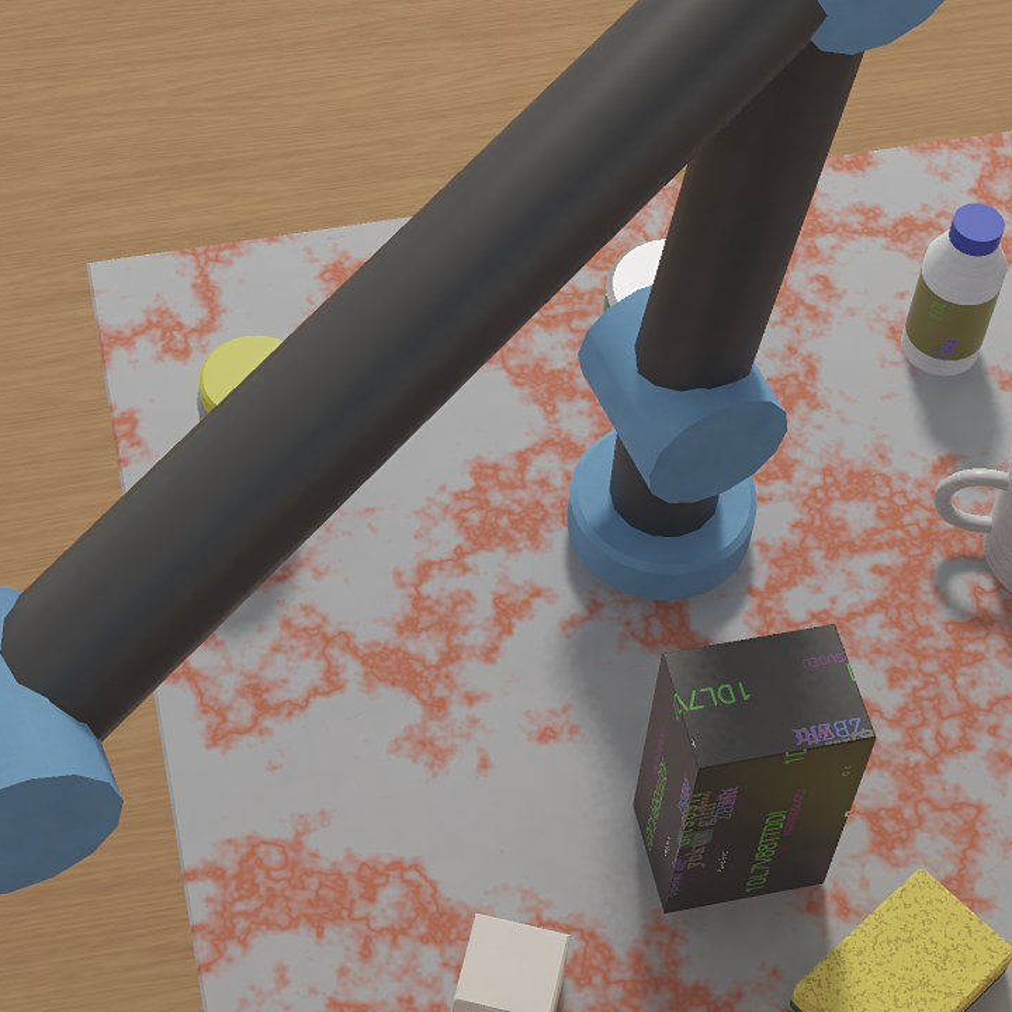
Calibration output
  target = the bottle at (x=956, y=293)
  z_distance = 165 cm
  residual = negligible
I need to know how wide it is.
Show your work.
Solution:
Distance from the camera = 165.0 cm (your figure)
Edges: (919, 276), (995, 301)
Apparent size = √((995 − 919)² + (301 − 276)²) = 80 px
Focal length ≈ 2230 px
Actual size = distance from the camera × apparent size ÷ focal length = 165.0 × 80 ÷ 2230 = 5.9 cm
